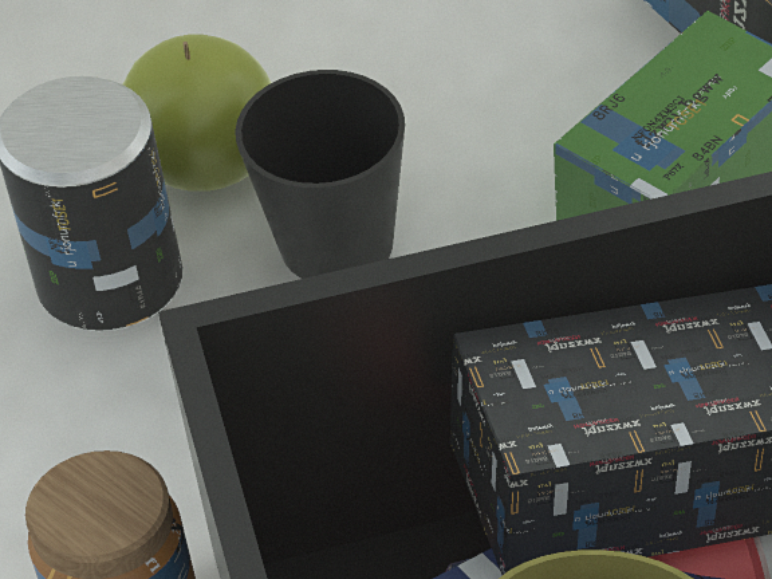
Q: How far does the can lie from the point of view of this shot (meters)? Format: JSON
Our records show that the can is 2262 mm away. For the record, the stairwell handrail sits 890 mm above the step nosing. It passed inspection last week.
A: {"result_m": 2.262}
